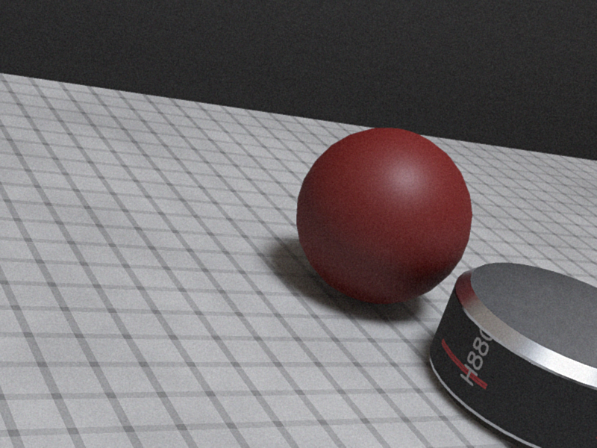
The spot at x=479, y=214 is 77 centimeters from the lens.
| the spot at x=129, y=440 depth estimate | 38.9 centimeters |
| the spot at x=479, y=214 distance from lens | 77 centimeters |
